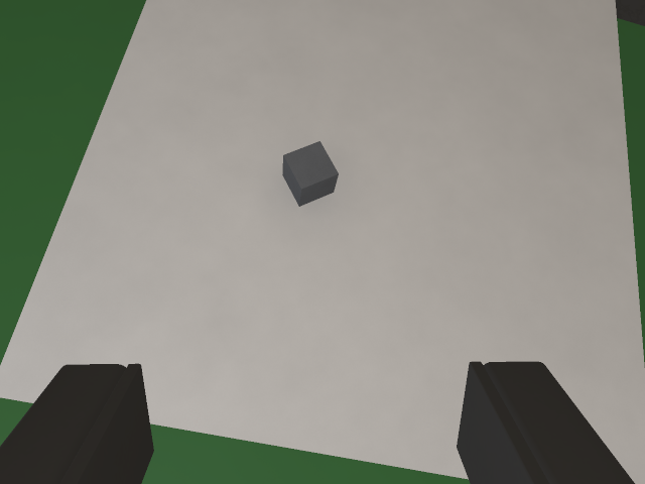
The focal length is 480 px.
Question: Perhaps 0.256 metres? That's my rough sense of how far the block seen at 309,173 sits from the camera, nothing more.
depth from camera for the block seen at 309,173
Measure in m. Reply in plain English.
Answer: Roughly 0.343 m from the viewpoint.

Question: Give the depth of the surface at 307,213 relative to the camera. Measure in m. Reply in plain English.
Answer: I'd say 0.365 m.

